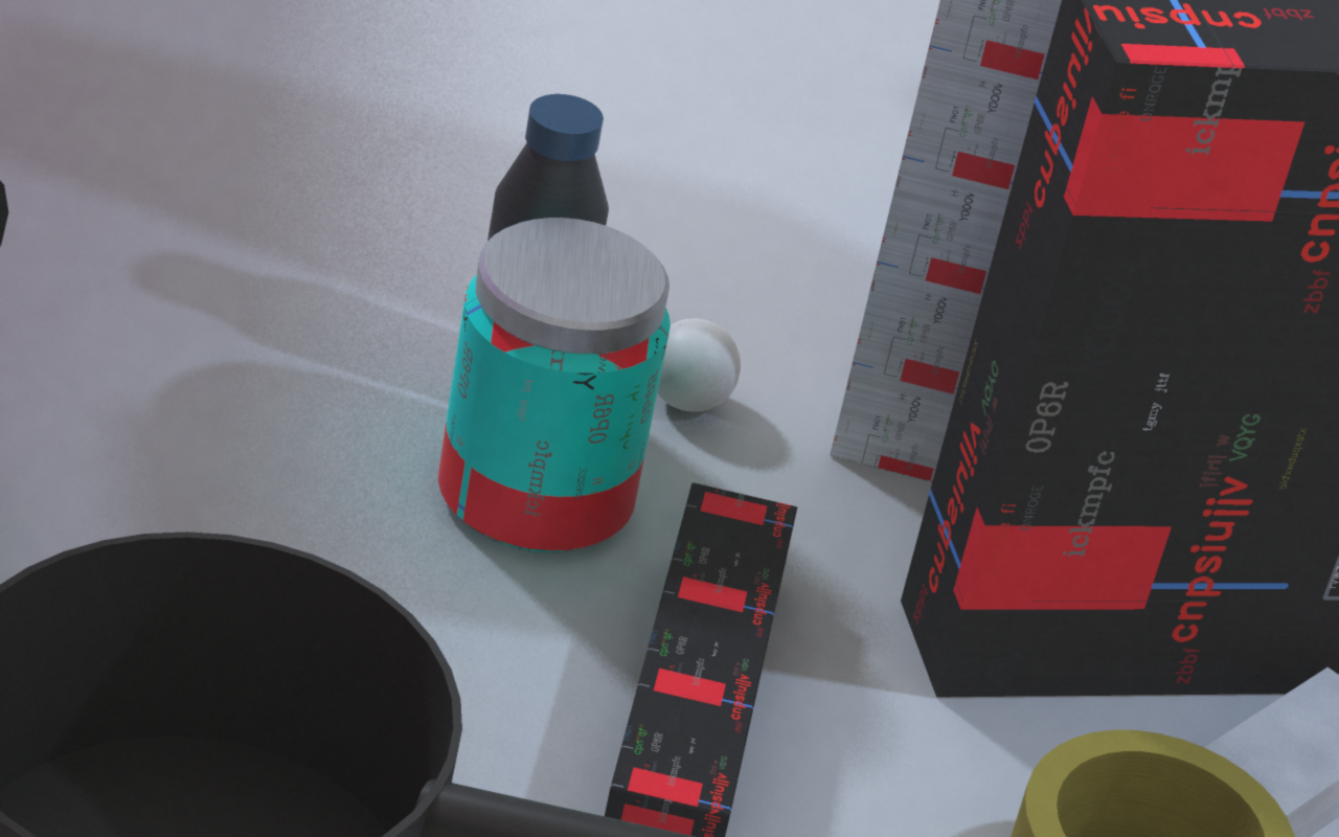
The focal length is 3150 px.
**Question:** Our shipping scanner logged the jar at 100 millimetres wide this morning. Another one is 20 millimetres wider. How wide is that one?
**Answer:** That comes to 120 millimetres.

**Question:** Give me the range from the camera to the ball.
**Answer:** In camera coordinates, the ball has a depth of 1661 millimetres.

